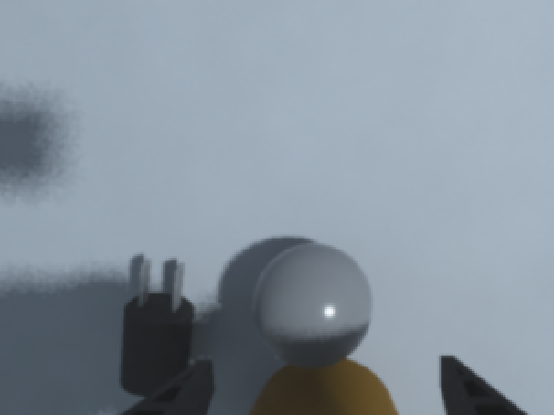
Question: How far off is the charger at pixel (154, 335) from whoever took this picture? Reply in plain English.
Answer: 19.9 centimeters.

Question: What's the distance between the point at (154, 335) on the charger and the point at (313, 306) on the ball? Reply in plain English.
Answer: It's about 6.6 centimeters.

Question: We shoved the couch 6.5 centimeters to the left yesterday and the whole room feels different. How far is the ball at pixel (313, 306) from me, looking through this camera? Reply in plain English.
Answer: Close to 16.7 centimeters.

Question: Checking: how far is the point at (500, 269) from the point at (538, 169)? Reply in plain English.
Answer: The distance is about 4.3 centimeters.

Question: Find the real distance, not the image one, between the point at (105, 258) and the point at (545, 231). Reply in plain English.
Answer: roughly 17.4 centimeters

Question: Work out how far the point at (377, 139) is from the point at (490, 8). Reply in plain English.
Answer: Looks like 6.2 centimeters.

